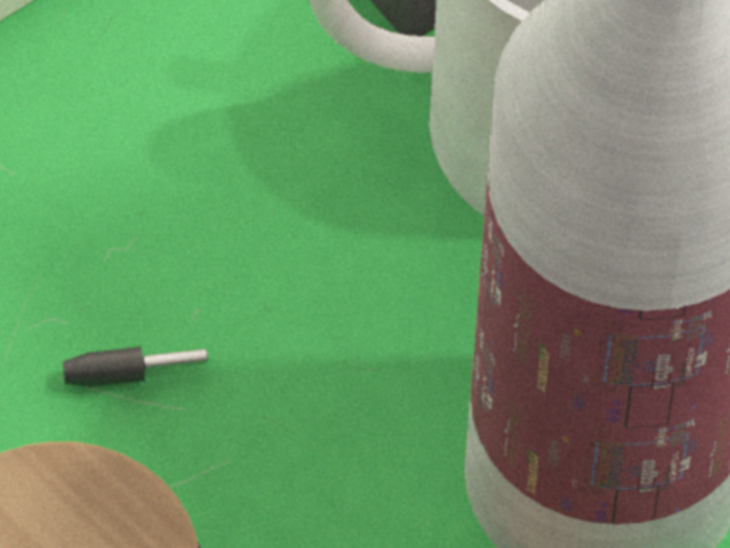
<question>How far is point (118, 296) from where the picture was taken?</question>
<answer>1.4 m</answer>
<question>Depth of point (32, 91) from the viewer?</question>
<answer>1.4 m</answer>
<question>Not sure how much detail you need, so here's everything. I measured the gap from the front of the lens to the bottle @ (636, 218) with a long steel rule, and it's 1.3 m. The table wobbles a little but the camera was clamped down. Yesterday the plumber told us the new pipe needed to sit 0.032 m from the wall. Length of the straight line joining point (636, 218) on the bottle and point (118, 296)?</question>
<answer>0.3 m</answer>
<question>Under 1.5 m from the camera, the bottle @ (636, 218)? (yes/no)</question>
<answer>yes</answer>
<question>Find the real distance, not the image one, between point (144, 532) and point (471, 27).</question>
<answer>0.2 m</answer>
